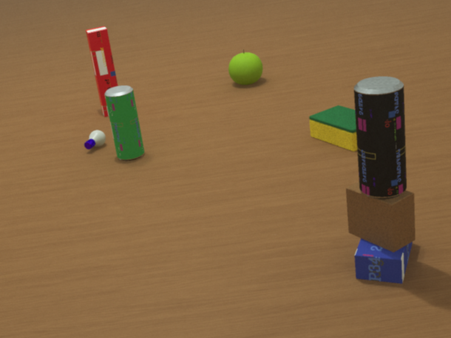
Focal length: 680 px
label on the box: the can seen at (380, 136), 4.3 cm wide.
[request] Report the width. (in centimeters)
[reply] 4.3 cm wide.
